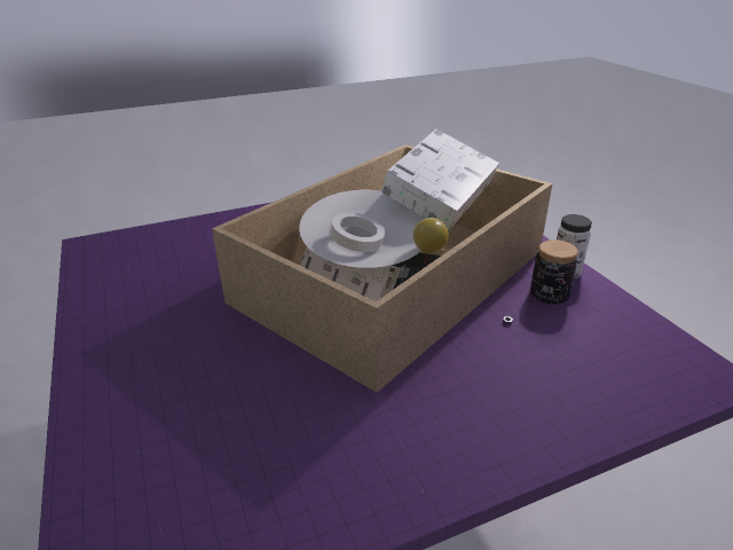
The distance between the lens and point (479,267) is 1059 mm.
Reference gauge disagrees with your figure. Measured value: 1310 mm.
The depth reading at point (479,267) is 1310 mm.
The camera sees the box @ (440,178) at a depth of 1429 mm.
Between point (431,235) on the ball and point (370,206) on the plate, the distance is 280 mm.
